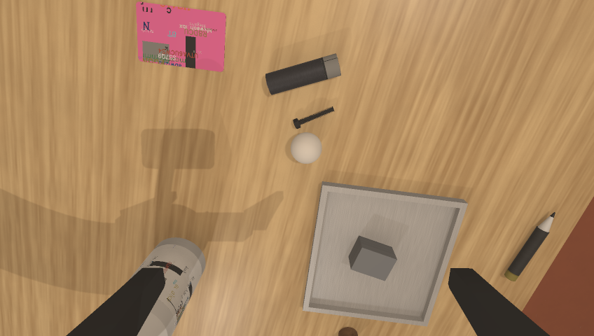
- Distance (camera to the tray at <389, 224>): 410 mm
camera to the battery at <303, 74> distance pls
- 334 mm
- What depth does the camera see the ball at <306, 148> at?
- 348 mm
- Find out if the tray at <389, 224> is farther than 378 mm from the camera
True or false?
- true
